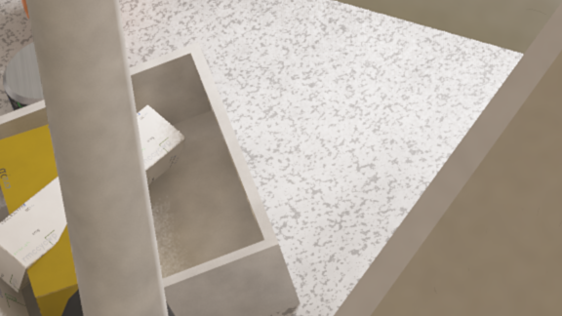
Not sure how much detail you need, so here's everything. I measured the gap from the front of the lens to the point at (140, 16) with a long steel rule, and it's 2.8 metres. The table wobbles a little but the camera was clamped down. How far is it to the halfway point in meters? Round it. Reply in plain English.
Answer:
It works out to 1.4 metres.
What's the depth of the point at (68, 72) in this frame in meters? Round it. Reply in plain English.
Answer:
The camera is 2.1 metres from the point at (68, 72).
